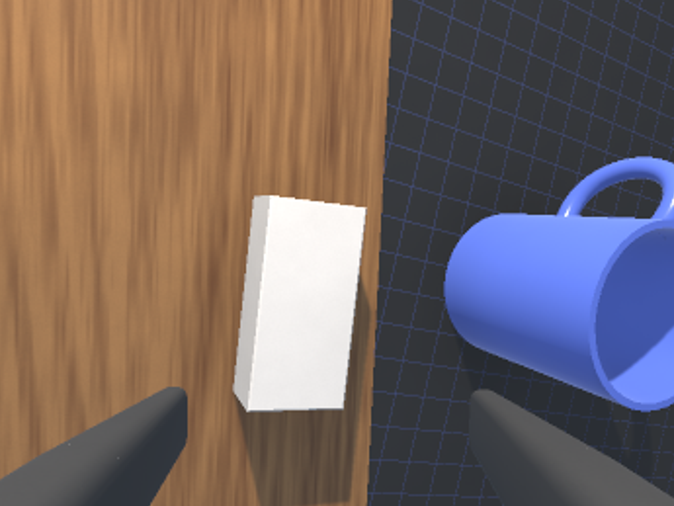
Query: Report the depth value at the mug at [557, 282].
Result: 22 cm
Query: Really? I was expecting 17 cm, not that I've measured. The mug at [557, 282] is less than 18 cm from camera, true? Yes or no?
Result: no
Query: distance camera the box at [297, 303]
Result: 22 cm
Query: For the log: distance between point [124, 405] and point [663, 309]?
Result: 24 cm
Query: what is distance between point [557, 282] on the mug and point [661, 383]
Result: 7 cm
